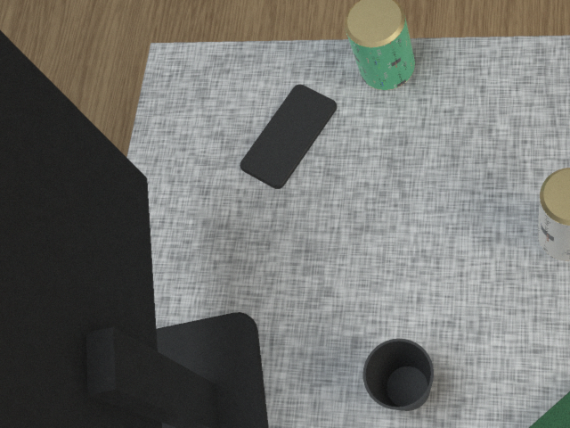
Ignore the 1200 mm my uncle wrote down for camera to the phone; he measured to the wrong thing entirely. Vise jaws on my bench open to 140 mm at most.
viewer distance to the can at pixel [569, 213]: 871 mm
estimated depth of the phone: 1090 mm
